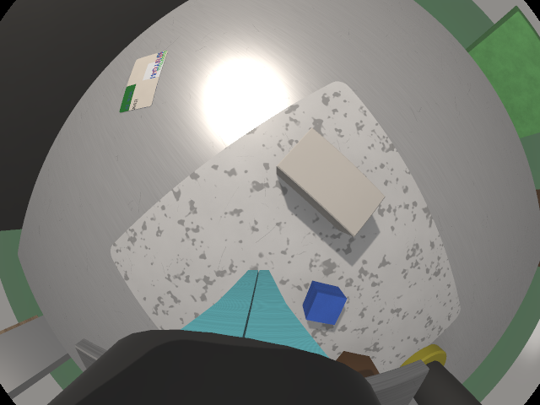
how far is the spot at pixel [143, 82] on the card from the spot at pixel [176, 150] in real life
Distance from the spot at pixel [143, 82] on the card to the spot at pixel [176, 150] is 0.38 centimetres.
0.38 centimetres can't be right. It looks like about 11.7 centimetres.
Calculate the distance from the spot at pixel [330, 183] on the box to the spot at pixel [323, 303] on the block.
~9.6 centimetres
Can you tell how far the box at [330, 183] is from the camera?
~13.5 centimetres
